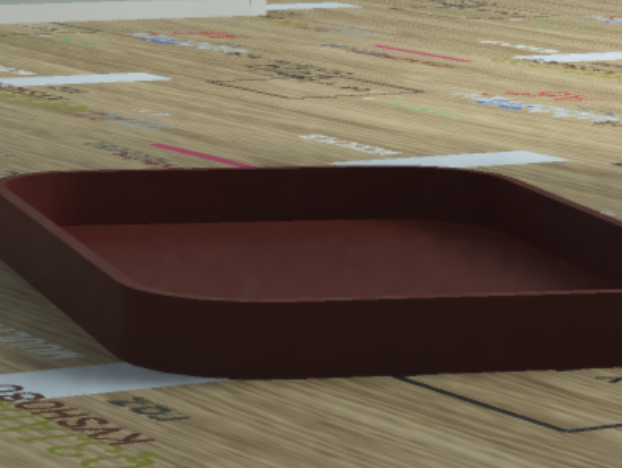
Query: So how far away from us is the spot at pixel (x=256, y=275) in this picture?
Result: Approx. 117 centimeters.
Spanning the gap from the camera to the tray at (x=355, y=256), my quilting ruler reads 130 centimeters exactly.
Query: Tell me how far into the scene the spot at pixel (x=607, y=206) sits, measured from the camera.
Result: Approx. 148 centimeters.
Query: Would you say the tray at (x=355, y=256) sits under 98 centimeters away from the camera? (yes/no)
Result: No.
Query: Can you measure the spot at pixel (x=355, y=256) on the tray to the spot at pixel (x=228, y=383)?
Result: Approx. 25 centimeters.
